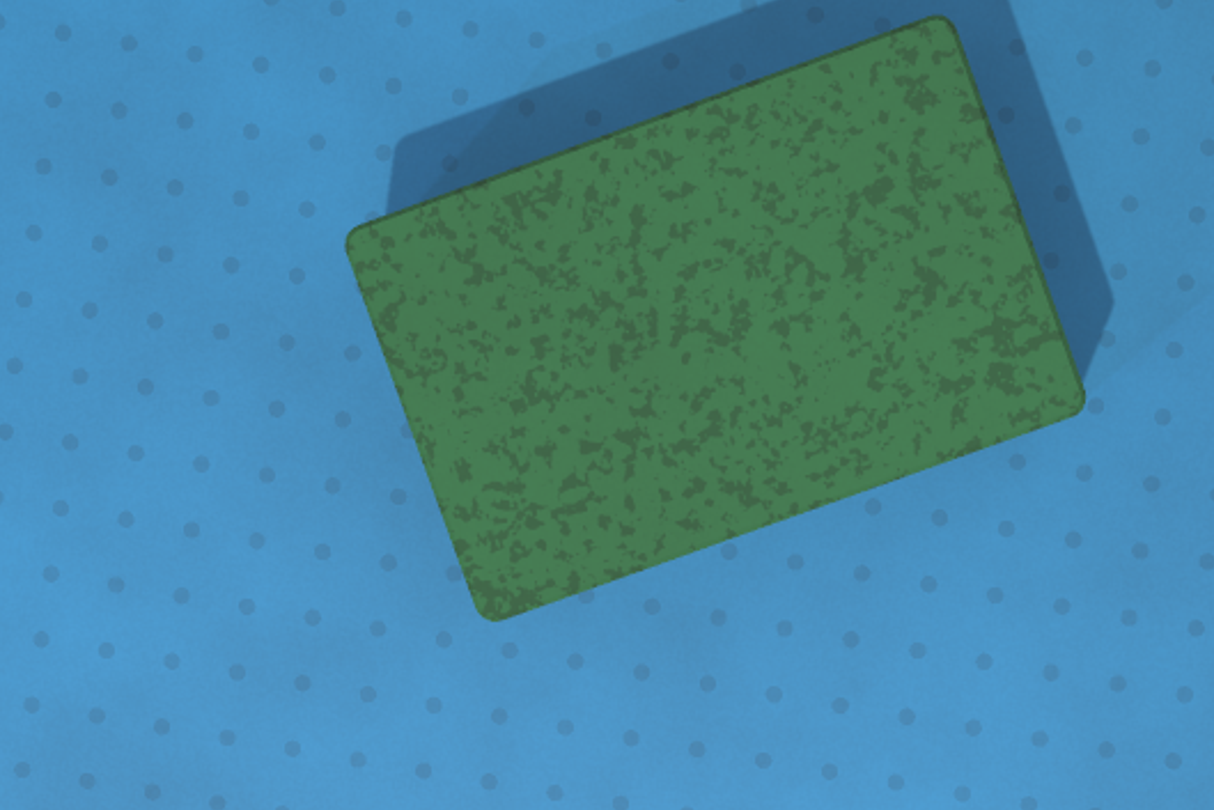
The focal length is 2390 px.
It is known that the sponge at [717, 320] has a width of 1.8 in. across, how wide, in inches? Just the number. 1.8
